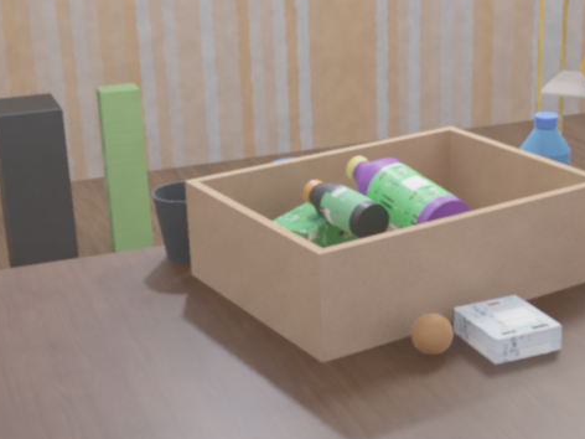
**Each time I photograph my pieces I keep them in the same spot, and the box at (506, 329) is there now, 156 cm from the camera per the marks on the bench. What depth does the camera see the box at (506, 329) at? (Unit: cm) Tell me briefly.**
Using the given value, 156 cm.

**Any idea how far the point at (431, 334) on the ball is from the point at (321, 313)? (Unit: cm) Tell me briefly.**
It comes to 14 cm.

